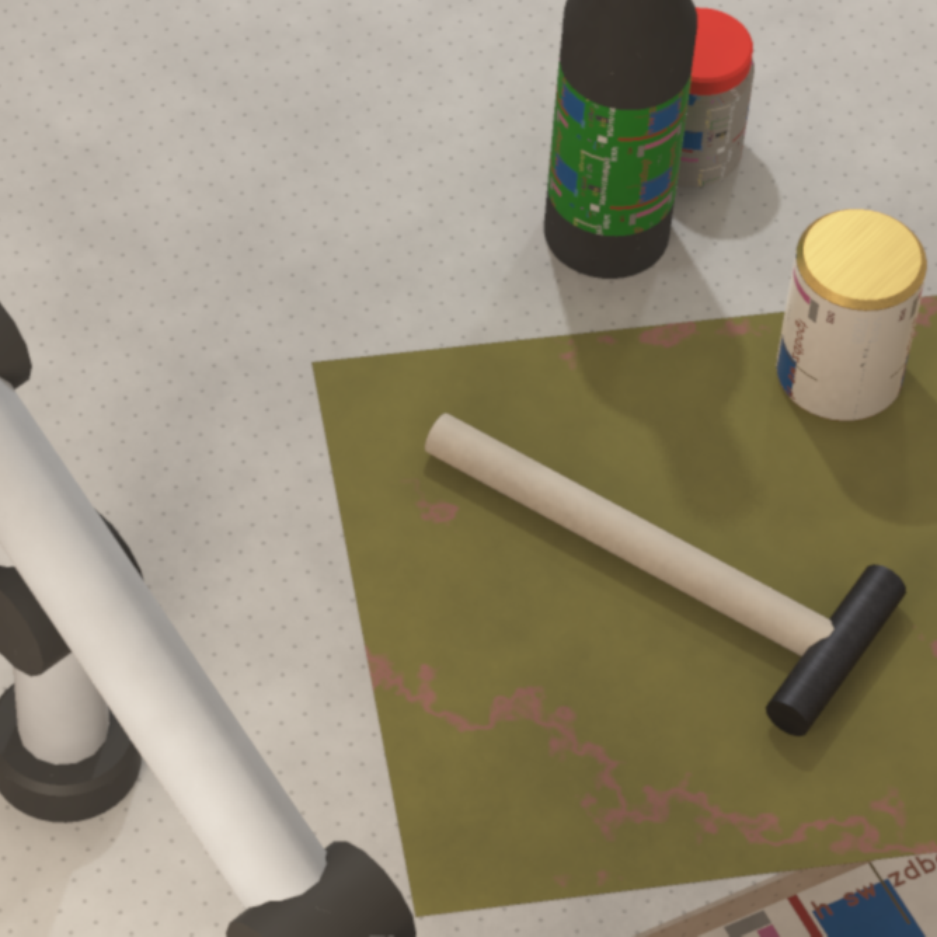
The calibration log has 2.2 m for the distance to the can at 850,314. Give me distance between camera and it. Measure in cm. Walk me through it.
Depth = 220.0 cm, as given
No estimate is needed, so the answer is 220.0 cm.
